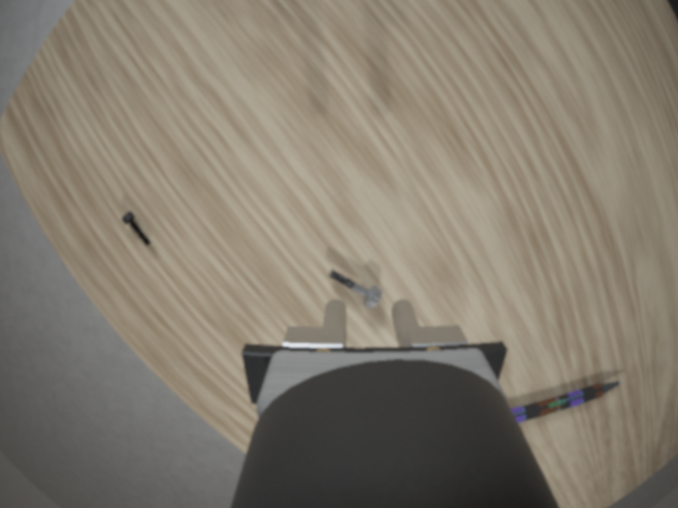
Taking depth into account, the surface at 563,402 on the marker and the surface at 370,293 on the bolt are 21cm apart.
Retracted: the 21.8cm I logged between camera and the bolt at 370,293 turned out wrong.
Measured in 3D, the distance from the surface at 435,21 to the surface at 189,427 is 159cm.
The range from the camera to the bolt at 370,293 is 20.8cm.
